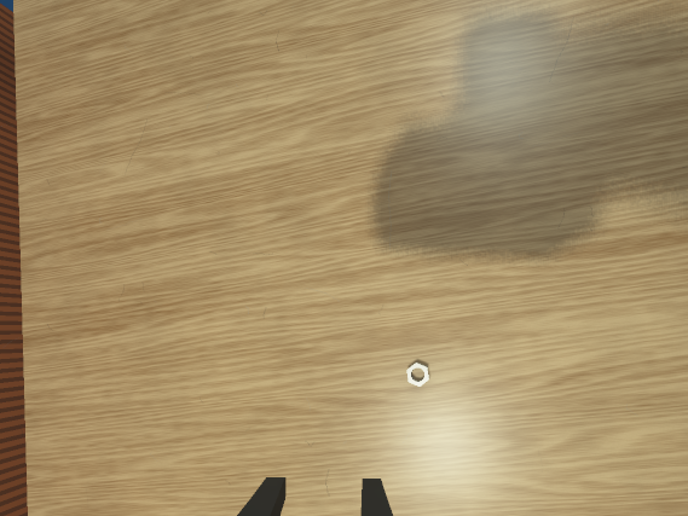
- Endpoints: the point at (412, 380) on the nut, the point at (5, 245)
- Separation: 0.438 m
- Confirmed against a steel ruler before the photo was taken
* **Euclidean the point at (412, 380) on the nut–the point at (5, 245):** 0.438 m
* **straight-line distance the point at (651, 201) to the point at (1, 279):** 0.555 m
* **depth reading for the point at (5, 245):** 0.48 m
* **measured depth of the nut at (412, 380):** 0.272 m
